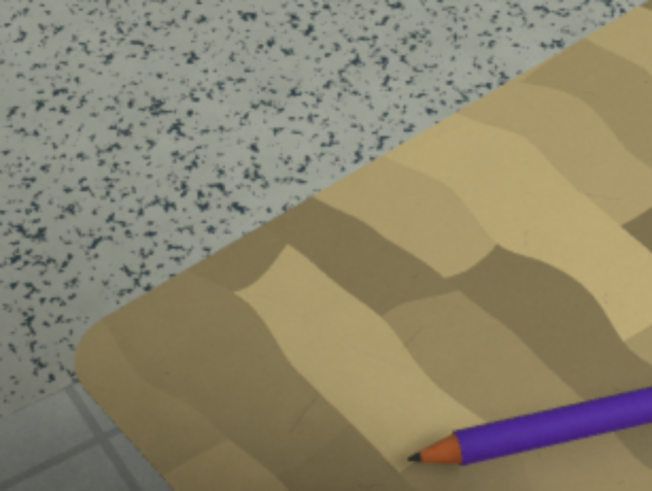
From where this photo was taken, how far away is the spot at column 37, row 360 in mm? 1484
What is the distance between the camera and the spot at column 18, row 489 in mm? 453
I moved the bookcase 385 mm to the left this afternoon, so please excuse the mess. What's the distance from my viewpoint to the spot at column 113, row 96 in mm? 1690
